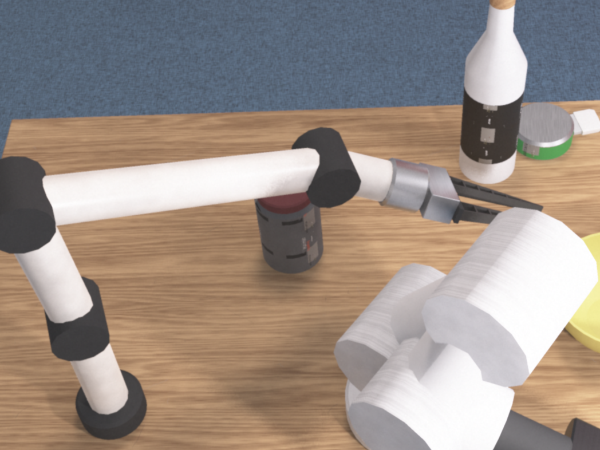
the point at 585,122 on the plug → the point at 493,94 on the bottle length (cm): 24
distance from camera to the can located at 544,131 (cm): 146
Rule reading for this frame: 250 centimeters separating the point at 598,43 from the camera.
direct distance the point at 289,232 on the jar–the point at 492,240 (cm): 41
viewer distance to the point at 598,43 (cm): 250
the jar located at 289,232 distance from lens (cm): 129
